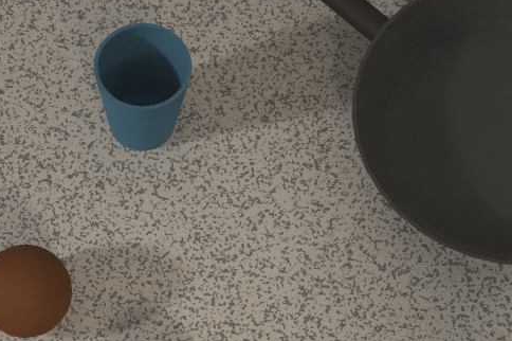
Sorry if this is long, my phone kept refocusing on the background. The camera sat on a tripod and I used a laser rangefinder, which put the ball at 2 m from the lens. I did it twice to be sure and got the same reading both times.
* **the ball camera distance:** 2 m
